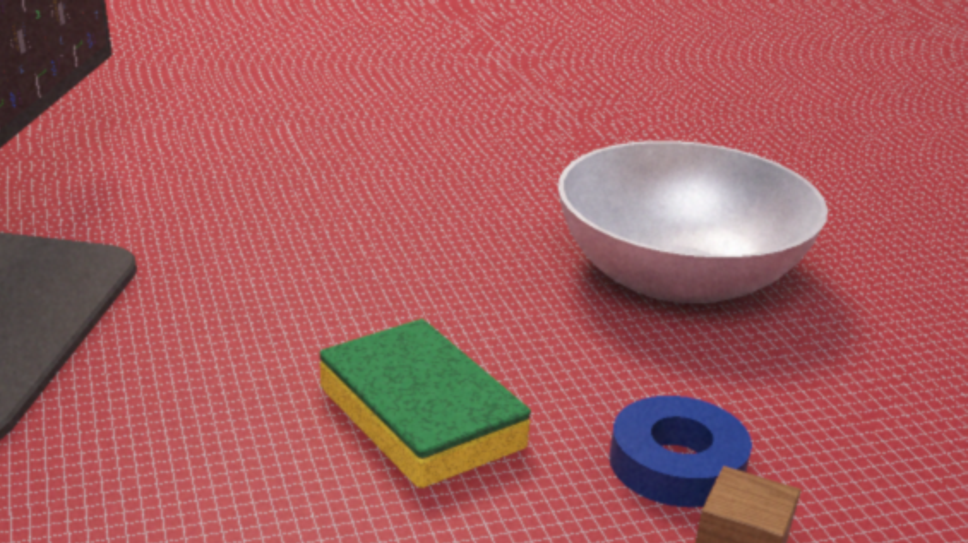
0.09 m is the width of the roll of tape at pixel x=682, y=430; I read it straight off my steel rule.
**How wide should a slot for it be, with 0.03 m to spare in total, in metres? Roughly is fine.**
It works out to 0.12 m.

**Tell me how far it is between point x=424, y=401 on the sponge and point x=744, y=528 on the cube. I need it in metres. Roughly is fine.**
Taking depth into account, point x=424, y=401 on the sponge and point x=744, y=528 on the cube are 0.24 m apart.

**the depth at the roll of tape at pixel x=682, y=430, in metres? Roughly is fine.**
The camera sees the roll of tape at pixel x=682, y=430 at a depth of 0.82 m.

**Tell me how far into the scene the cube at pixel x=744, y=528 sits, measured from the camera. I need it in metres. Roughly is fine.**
The distance from the camera to the cube at pixel x=744, y=528 is 0.69 m.

